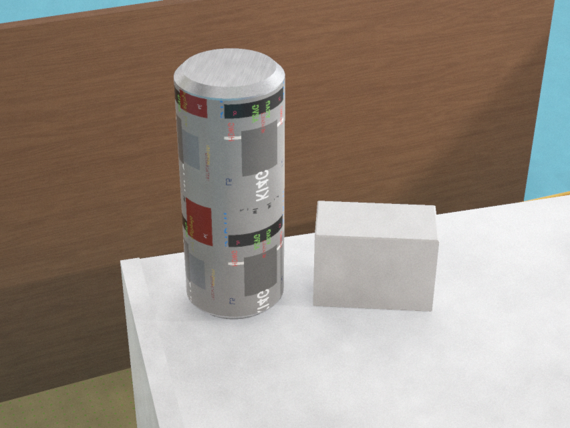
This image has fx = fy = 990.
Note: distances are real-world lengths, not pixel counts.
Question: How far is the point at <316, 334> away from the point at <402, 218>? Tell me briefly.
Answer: Roughly 7.6 cm.

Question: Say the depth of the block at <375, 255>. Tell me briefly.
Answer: Looks like 51.2 cm.

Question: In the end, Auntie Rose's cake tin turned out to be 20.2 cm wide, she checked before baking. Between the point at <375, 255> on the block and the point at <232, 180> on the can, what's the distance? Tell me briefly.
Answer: roughly 9 cm

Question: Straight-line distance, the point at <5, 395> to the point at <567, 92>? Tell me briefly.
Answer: 251.9 cm or so.

